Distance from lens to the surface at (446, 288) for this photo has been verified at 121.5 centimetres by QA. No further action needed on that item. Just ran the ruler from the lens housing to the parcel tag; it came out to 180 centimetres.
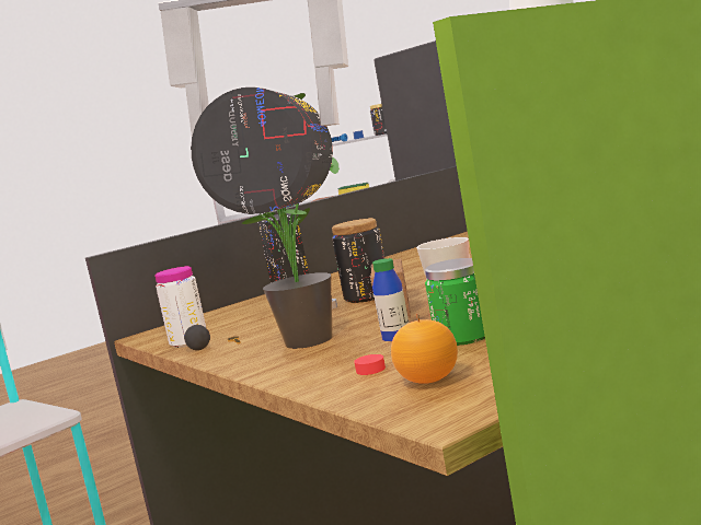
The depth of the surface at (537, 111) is 75.7 centimetres.
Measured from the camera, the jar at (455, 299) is 121.5 centimetres away.
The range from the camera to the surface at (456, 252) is 142.4 centimetres.
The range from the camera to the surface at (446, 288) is 121.5 centimetres.
